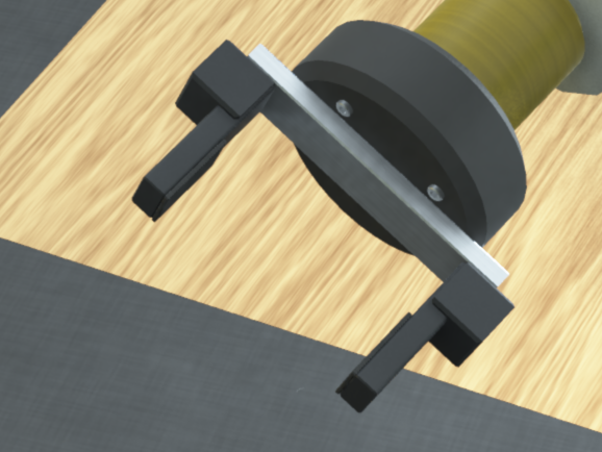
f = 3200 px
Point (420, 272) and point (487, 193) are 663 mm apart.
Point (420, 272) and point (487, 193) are 663 mm apart.
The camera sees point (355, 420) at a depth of 1634 mm.
